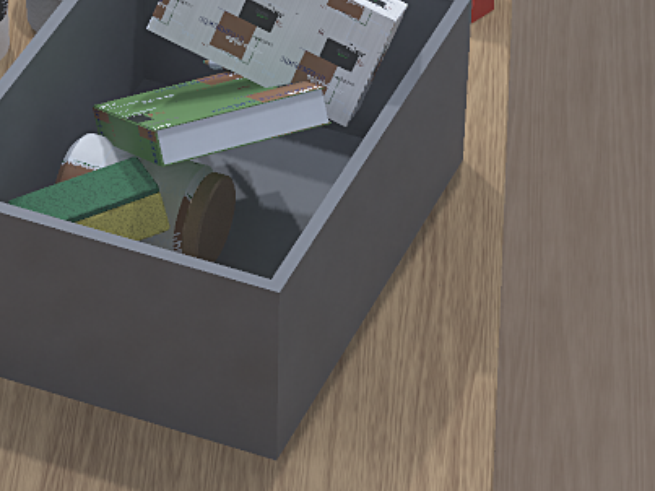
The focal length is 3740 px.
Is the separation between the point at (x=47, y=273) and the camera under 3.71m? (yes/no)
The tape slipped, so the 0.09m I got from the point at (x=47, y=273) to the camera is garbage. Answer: Yes
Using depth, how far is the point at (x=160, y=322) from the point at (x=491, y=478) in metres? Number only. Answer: 0.28
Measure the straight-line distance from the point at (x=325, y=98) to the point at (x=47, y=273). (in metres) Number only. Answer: 0.27
